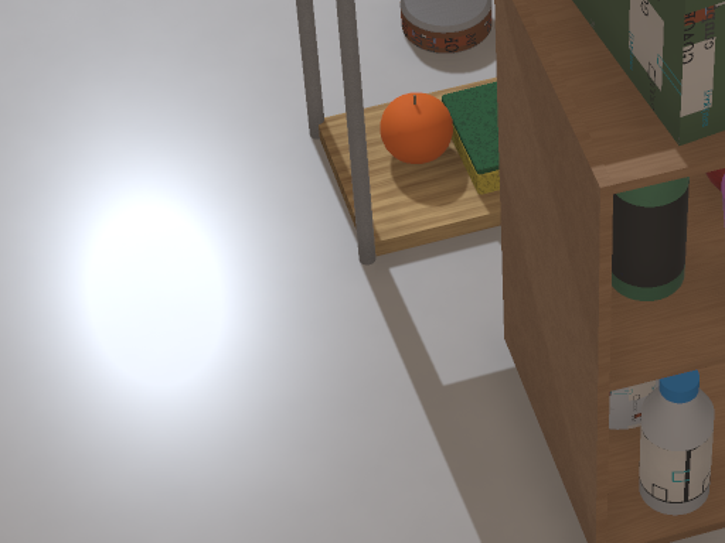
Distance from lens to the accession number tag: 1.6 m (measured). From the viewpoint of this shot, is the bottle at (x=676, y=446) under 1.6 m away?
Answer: Nope
